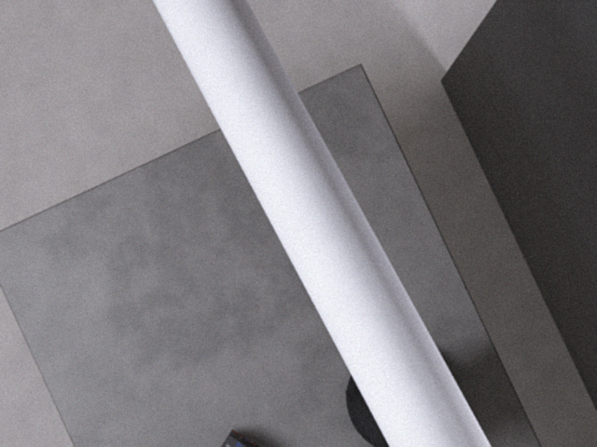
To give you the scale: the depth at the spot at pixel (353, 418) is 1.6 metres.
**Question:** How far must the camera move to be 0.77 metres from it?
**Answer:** 0.83 metres.

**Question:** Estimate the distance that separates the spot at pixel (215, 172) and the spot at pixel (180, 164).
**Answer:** 0.04 metres.

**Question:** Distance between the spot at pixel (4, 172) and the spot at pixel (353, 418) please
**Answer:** 1.02 metres.

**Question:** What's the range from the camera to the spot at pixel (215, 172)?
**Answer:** 1.64 metres.

